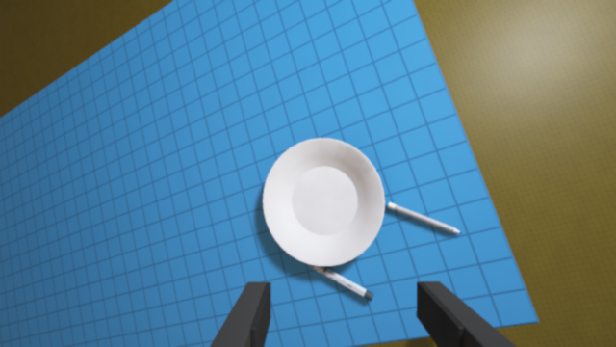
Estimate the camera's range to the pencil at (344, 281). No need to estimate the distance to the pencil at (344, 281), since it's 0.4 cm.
0.4 cm can't be right. It looks like about 0.4 metres.
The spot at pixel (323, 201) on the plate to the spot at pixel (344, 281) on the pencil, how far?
0.115 metres
